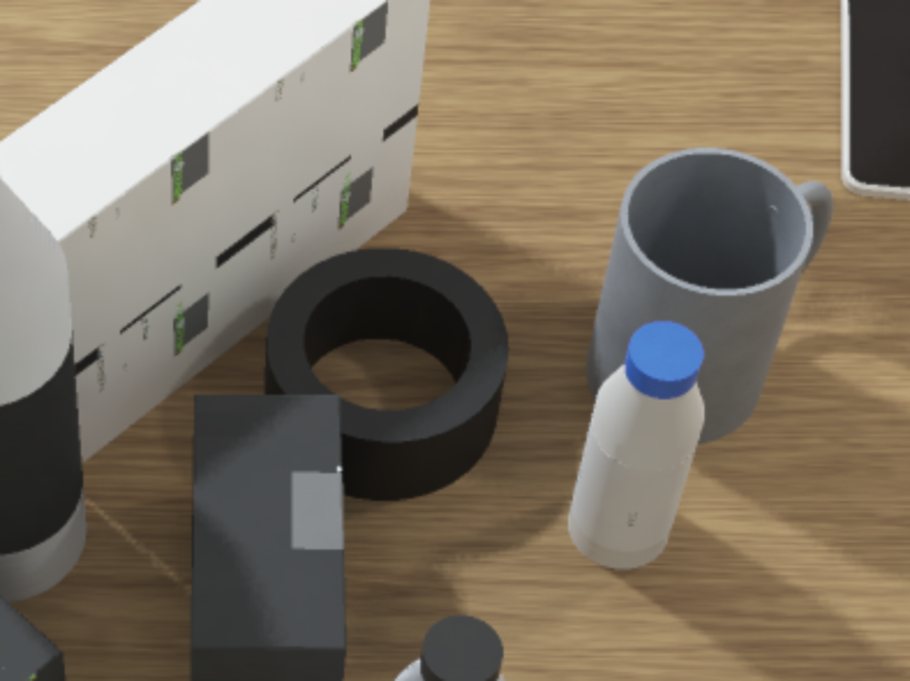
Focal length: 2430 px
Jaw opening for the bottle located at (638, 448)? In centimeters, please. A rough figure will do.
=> That'd be about 4 cm.
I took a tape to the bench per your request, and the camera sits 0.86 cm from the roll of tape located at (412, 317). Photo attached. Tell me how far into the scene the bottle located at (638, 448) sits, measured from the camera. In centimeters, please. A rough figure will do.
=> I'd say 102 cm.
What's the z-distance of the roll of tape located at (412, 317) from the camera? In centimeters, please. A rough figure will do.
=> Roughly 114 cm. The 0.86 cm figure must have the wrong number or unit.
